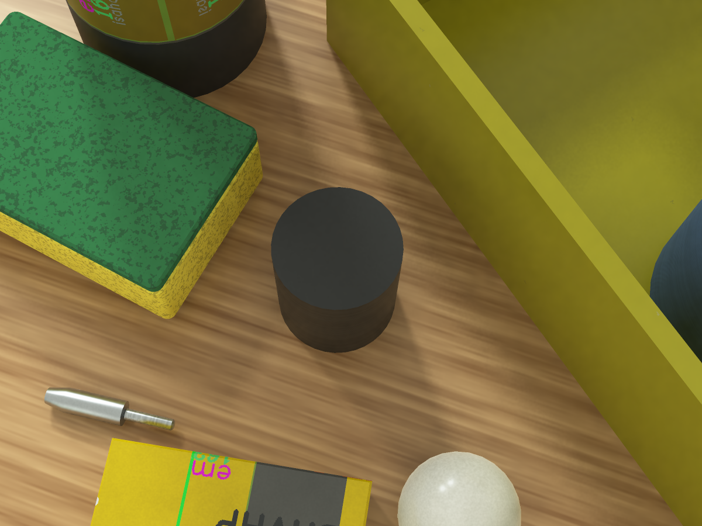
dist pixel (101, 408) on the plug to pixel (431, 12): 20.6 cm
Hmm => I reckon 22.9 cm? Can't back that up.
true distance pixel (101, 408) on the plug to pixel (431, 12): 20.6 cm
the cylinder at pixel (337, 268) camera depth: 32.7 cm
